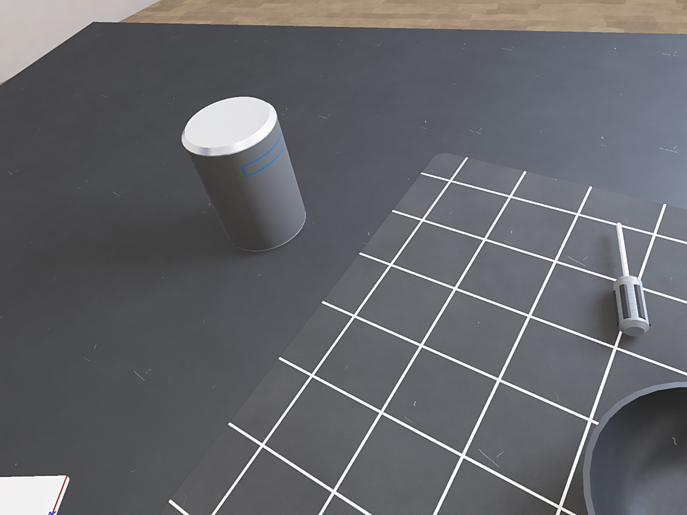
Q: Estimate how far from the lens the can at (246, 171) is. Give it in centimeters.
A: 36.7 cm
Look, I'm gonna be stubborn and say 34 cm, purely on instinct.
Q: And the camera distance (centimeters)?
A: 36.7 cm
